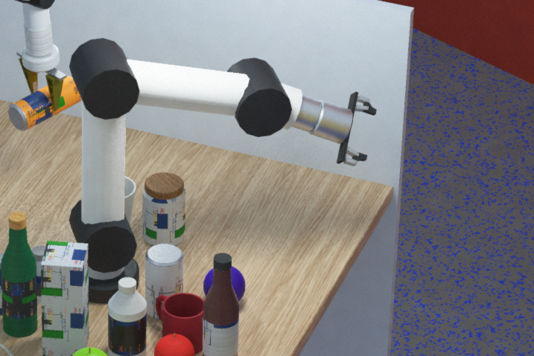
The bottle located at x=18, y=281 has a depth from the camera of 478cm.
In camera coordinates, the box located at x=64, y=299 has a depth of 472cm.
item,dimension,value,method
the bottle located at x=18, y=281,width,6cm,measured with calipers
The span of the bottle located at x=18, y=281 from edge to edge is 6cm.
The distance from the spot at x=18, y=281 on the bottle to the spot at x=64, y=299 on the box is 11cm.
